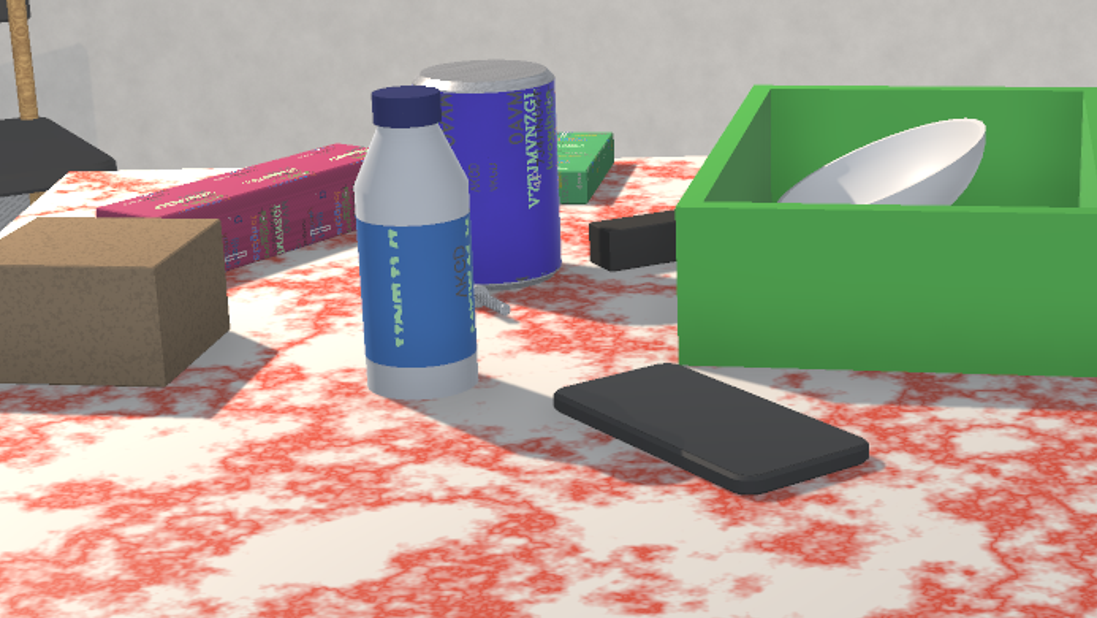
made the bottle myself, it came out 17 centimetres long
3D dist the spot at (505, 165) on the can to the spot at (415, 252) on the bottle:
21.4 centimetres.
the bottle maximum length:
17 centimetres.
